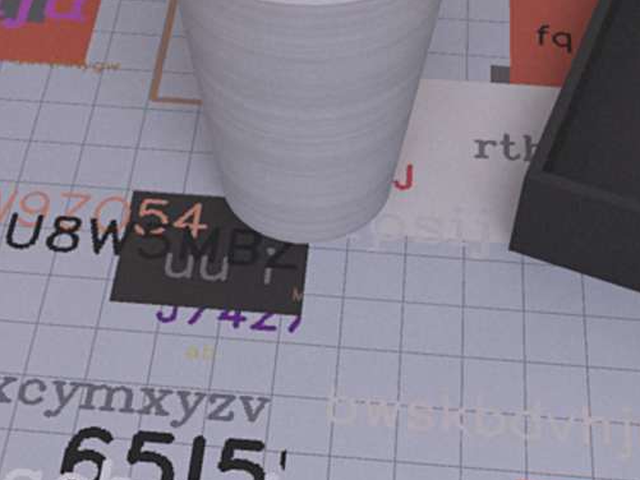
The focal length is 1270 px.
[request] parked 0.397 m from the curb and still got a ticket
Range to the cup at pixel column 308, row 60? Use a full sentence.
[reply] The z-distance from the camera to the cup at pixel column 308, row 60 is 0.342 m.
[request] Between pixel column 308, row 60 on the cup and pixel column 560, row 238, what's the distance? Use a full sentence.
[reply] Going straight from pixel column 308, row 60 on the cup to pixel column 560, row 238 covers 0.113 m.
